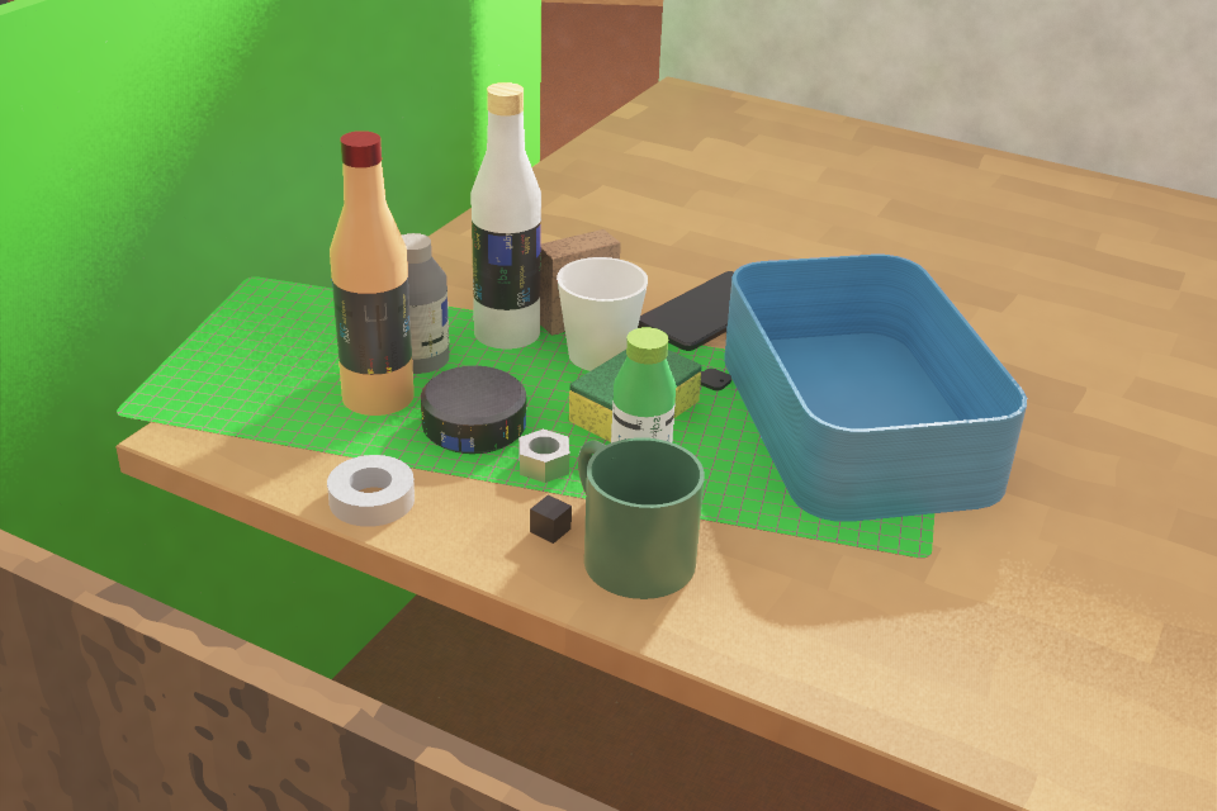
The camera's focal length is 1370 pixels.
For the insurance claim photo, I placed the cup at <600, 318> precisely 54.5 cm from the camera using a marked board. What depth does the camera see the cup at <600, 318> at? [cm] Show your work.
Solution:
Distance from the camera ≈ 54.5 cm (as stated)
There's nothing to calculate: the depth is 54.5 cm.
